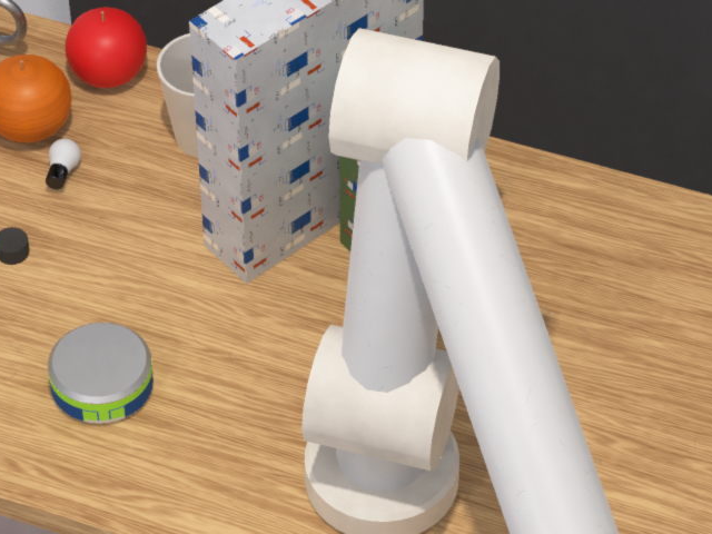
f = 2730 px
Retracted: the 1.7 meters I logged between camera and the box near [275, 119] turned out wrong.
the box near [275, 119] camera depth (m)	2.21
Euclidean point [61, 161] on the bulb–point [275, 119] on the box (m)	0.27
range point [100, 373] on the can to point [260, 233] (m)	0.19
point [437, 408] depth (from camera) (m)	2.06
